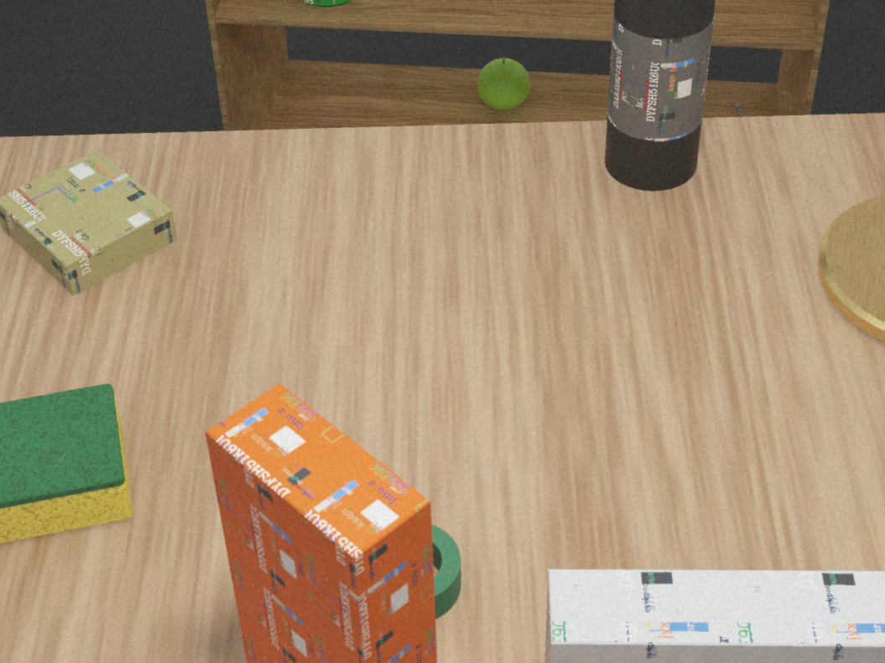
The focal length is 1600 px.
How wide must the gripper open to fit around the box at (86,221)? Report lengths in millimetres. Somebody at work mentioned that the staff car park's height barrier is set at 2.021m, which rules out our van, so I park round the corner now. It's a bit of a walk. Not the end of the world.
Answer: 83 millimetres
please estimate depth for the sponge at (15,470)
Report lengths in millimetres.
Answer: 835 millimetres
